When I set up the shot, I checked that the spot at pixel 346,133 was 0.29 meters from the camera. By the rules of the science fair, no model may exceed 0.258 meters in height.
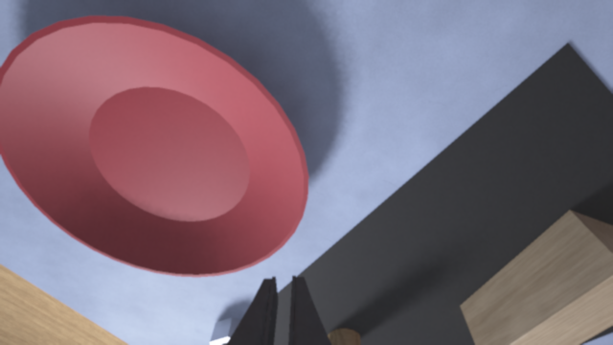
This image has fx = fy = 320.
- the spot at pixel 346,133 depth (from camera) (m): 0.29
